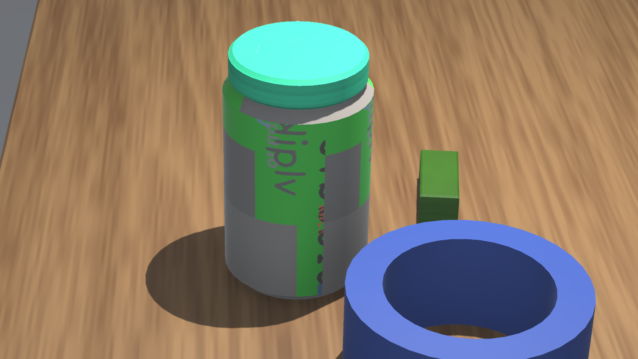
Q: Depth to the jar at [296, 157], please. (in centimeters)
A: 69.4 cm
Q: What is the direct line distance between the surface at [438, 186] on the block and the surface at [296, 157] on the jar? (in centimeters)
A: 12.5 cm
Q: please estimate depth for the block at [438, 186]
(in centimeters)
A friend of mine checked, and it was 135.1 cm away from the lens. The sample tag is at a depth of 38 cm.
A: 135.1 cm
